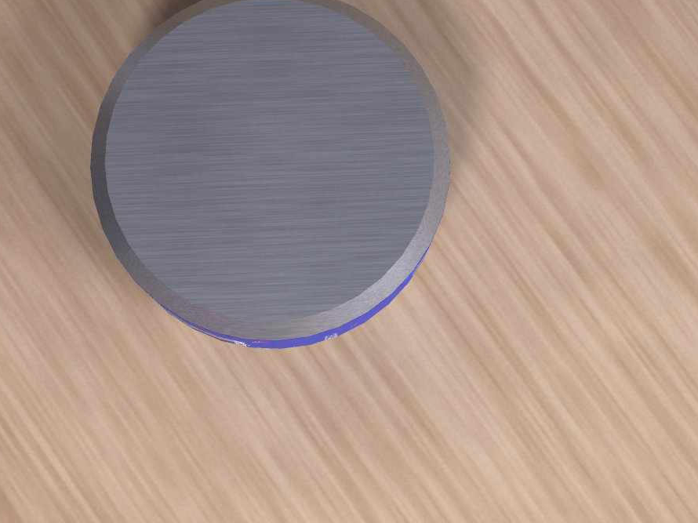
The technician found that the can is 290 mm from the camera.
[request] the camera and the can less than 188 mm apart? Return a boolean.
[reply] False
